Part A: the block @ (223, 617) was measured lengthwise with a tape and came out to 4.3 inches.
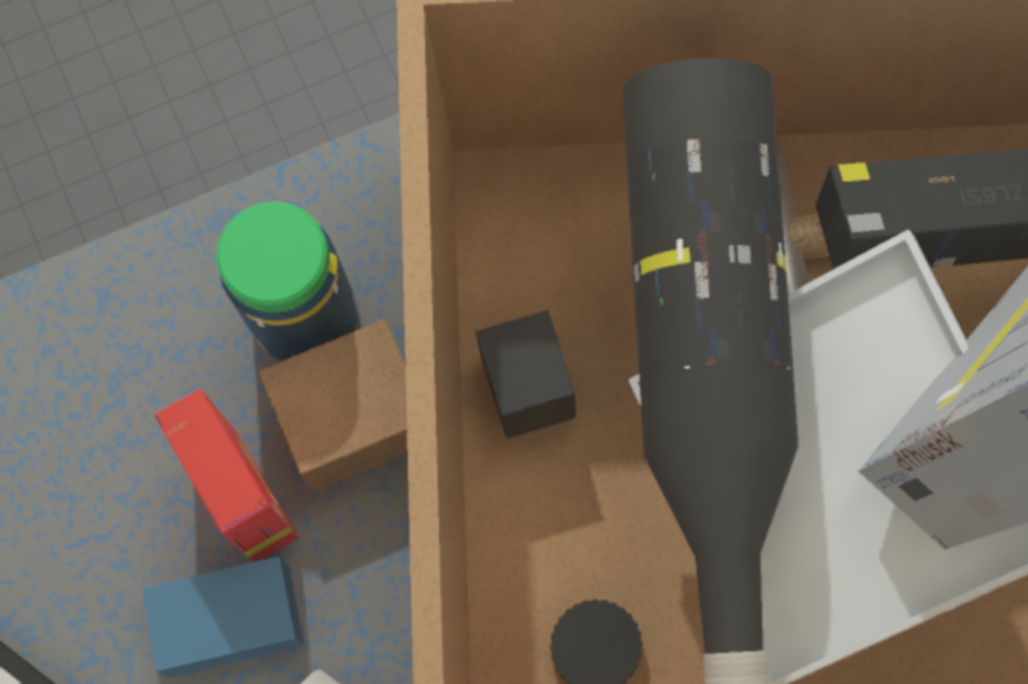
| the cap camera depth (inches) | 47.1 |
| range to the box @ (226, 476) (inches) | 44.5 |
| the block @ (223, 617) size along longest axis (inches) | 4.3 |
